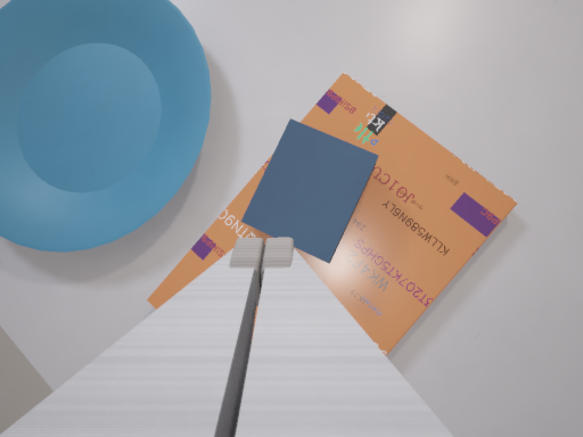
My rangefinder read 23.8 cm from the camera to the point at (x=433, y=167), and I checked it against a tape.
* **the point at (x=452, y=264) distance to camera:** 23 cm.
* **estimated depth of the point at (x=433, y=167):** 23.8 cm.
